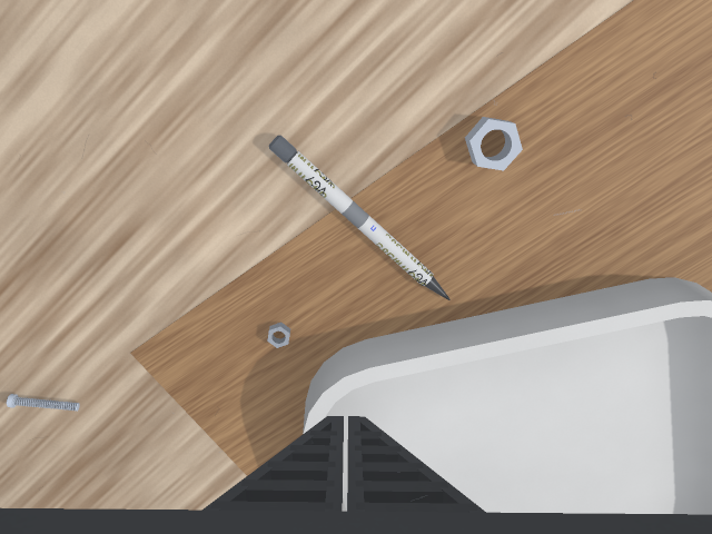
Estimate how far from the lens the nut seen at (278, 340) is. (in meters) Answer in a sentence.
The z-distance from the camera to the nut seen at (278, 340) is 0.277 m.
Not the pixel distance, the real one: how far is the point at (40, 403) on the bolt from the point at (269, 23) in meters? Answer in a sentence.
The 3D distance between the point at (40, 403) on the bolt and the point at (269, 23) comes to 0.202 m.
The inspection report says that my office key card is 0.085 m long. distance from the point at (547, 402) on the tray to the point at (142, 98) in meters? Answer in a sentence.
In the real scene, the point at (547, 402) on the tray and the point at (142, 98) are separated by 0.23 m, point to point.
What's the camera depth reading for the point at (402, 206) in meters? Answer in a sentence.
The distance between the lens and the point at (402, 206) is 0.26 m.
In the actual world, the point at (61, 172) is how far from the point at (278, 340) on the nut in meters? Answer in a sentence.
The Euclidean distance from the point at (278, 340) on the nut to the point at (61, 172) measures 0.117 m.
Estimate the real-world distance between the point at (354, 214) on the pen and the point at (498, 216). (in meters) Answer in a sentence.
In the real scene, the point at (354, 214) on the pen and the point at (498, 216) are separated by 0.064 m, point to point.
